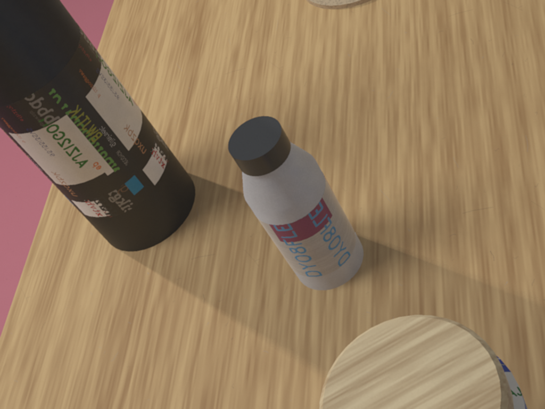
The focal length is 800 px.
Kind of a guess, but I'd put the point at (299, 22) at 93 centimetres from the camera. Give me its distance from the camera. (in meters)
0.653 meters

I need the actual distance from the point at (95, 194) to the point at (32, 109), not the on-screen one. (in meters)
0.077 meters

